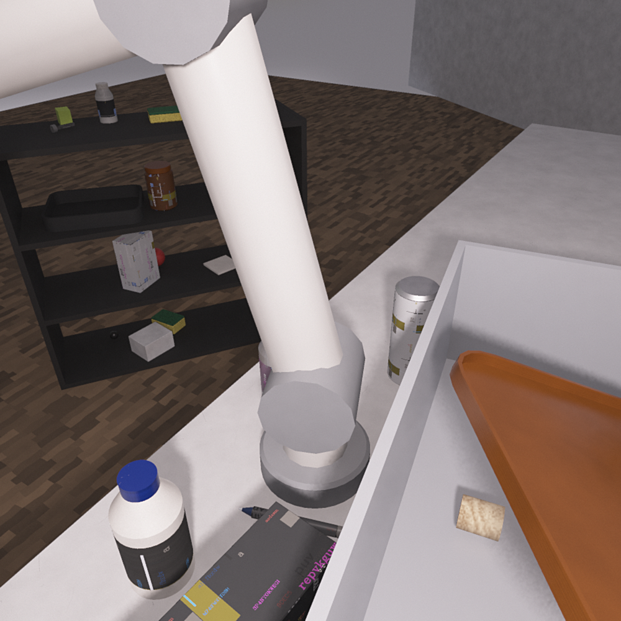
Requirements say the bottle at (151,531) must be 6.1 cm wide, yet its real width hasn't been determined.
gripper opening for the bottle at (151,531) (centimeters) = 5.6
